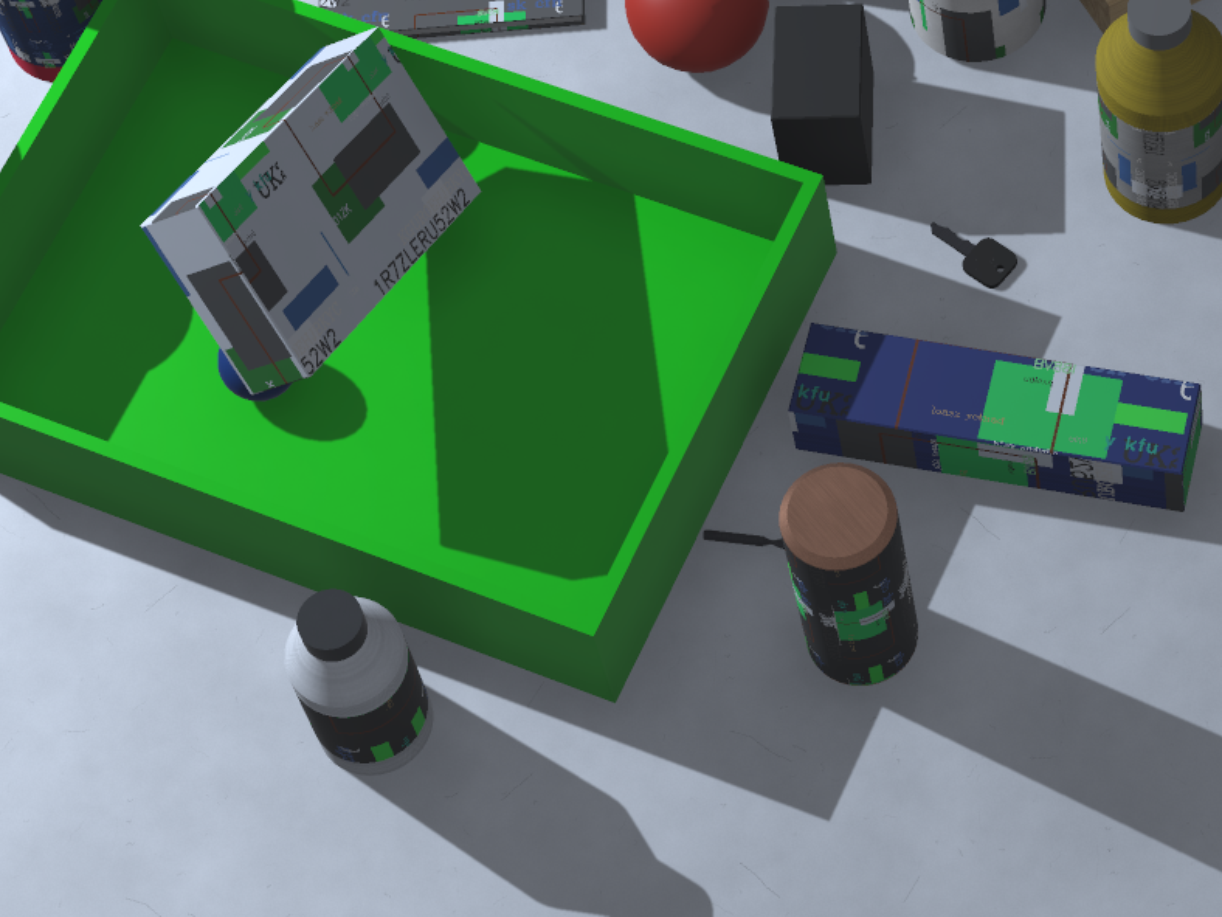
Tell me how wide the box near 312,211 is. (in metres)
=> I'd put it at 0.1 metres.
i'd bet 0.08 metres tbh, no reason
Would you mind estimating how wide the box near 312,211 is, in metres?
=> 0.1 metres or so.
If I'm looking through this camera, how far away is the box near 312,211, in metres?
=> It's about 2.09 metres away.
